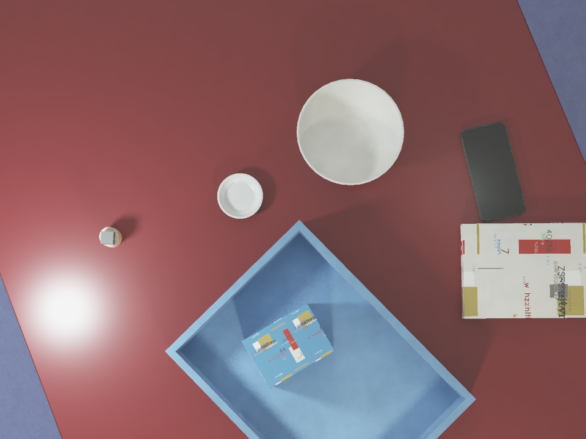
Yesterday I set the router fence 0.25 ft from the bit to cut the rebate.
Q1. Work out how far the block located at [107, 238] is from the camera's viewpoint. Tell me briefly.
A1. 6.6 ft, roughly.

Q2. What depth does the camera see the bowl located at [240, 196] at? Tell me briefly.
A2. I'd say 6.8 ft.

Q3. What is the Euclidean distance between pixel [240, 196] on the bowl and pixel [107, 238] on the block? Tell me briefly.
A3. ~0.8 ft

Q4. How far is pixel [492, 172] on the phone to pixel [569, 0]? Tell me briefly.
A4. Approximately 3 ft.

